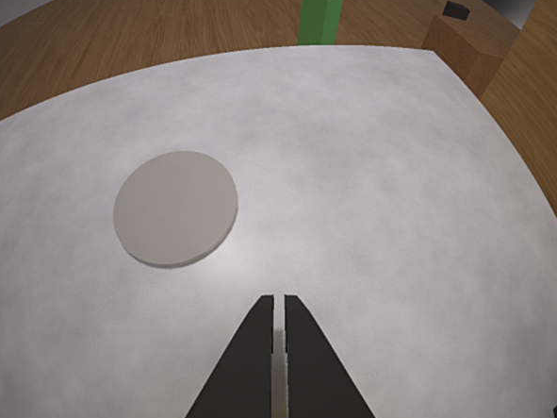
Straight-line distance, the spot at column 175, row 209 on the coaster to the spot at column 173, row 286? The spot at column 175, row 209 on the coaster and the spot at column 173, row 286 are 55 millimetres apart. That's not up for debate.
55 millimetres

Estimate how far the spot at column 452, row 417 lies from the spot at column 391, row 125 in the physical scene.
254 millimetres

